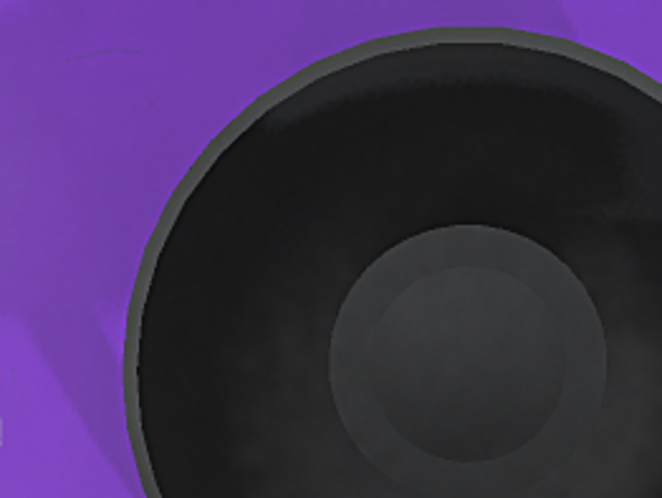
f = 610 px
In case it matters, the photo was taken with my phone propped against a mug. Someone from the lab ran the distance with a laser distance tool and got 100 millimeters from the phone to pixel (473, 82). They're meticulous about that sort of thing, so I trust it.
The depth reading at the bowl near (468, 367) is 127 millimeters.
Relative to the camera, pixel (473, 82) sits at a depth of 100 millimeters.
